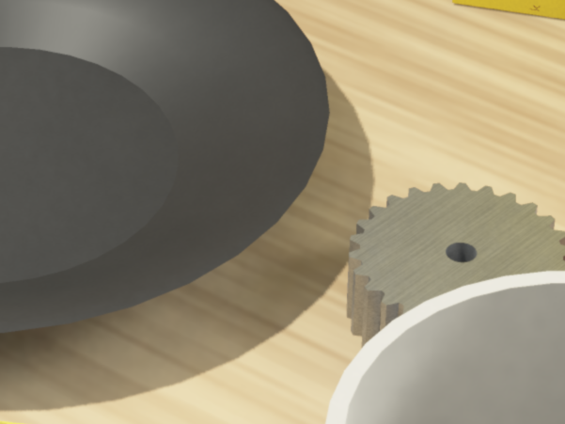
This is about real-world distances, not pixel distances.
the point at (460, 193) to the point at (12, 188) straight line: 4 inches.
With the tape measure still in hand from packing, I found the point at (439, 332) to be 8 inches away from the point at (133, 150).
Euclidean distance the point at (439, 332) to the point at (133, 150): 8 inches.
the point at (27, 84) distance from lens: 24 inches.
